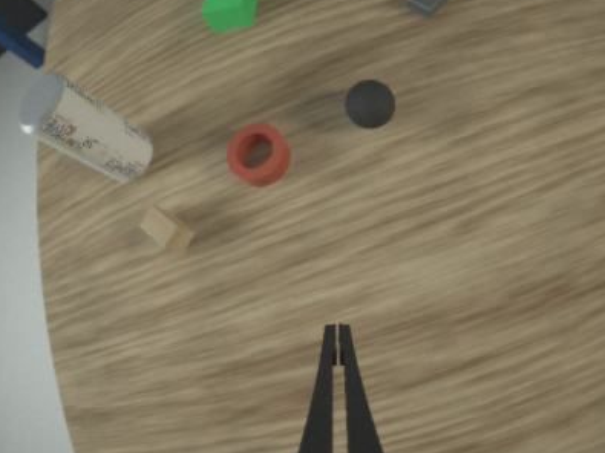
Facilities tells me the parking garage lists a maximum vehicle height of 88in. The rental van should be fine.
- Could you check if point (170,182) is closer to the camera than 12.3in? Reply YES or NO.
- NO
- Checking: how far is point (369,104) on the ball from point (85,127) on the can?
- Around 8.8in
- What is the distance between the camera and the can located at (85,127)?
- Around 11.4in
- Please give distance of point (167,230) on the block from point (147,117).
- Around 5.8in
